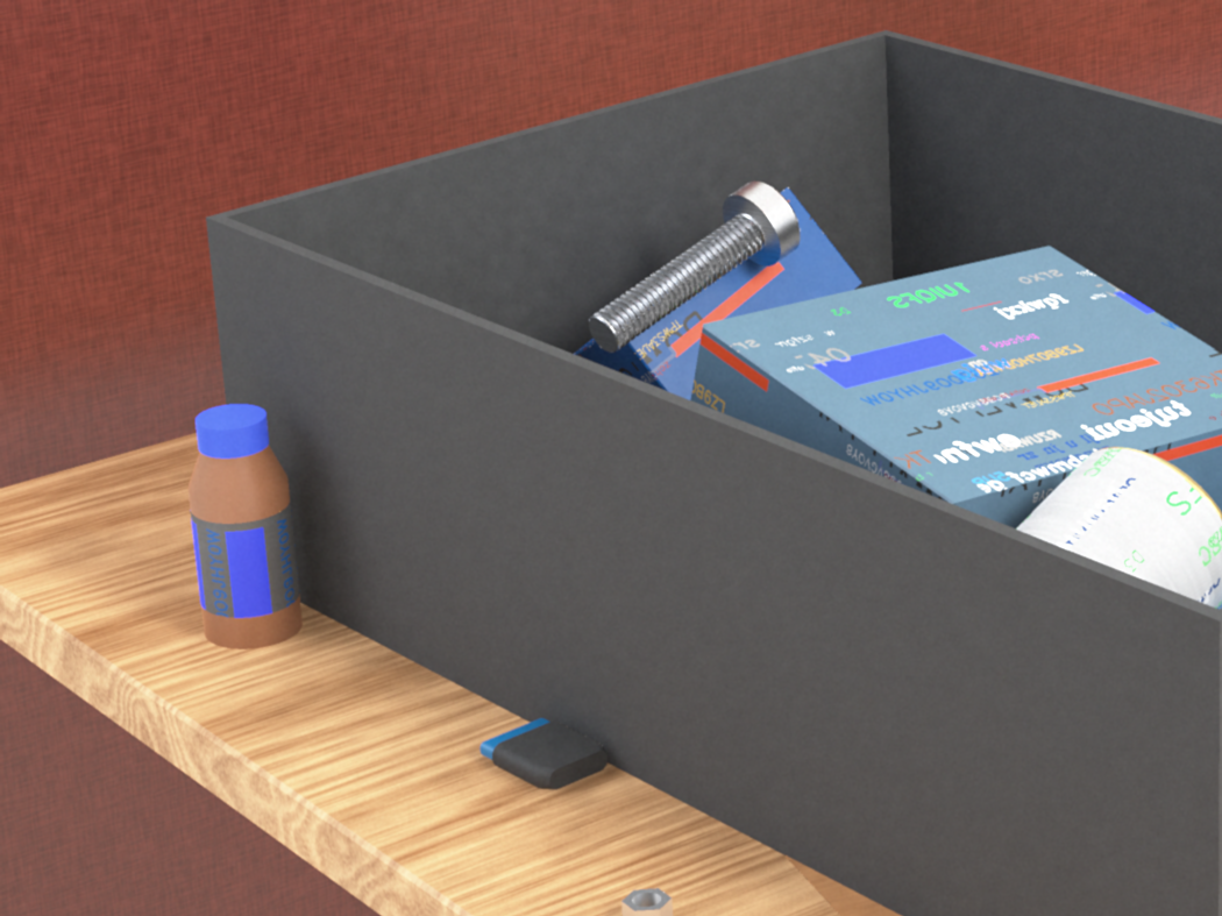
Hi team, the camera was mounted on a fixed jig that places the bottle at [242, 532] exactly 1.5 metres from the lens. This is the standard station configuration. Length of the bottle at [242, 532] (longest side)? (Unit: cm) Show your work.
Distance = 150.0 cm (as stated)
Endpoints: (229, 406), (256, 647)
Span in pixels = sqrt((256 - 229)^2 + (647 - 406)^2) = 243 px
Focal length ≈ 3580 px
Actual span = distance * span in pixels / focal length = 150.0 * 243 / 3580 = 10.2 cm
